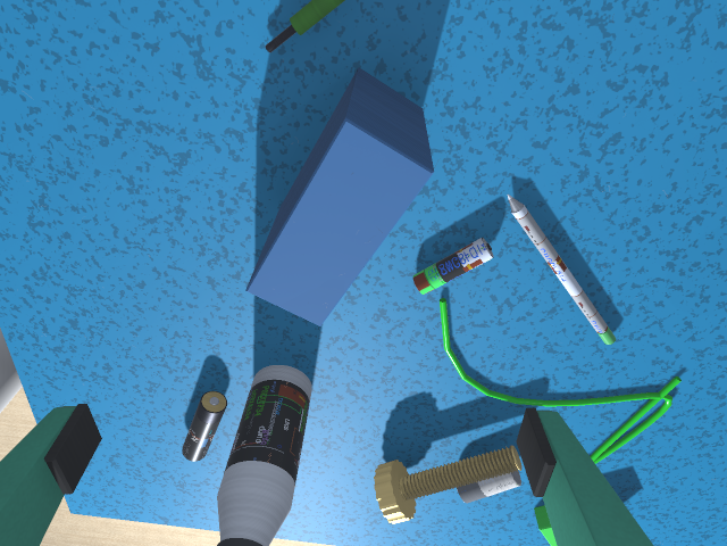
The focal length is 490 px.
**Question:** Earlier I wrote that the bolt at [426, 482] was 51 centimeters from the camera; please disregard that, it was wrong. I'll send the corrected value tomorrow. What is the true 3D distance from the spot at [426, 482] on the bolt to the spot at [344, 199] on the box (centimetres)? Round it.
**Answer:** 29 centimeters

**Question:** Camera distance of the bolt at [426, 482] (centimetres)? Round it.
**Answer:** 40 centimeters

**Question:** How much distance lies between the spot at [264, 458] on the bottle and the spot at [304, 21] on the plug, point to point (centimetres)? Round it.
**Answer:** 25 centimeters

